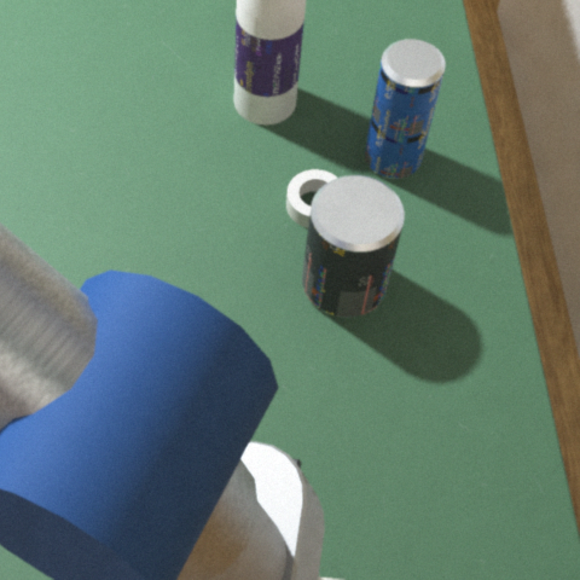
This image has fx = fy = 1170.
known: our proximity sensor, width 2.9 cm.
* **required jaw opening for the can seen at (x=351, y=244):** 7.1 cm
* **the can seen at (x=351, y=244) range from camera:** 91 cm
